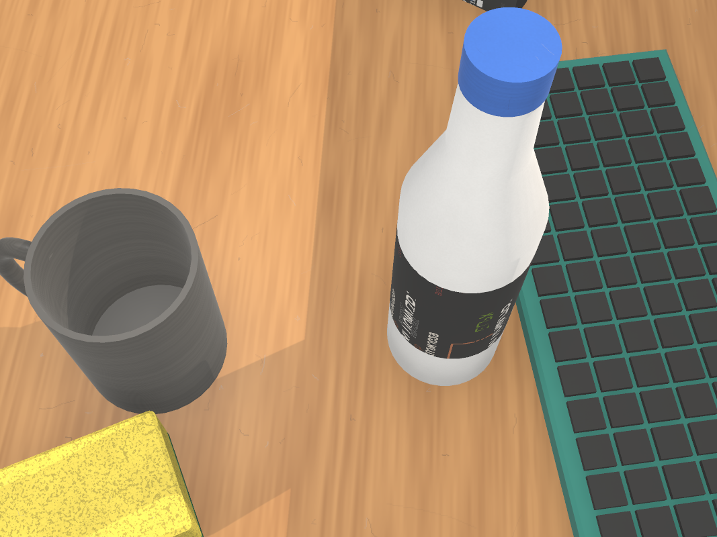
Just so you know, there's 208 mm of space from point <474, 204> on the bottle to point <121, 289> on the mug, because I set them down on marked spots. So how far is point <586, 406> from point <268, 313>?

155 mm

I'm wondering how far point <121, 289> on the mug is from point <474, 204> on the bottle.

208 mm

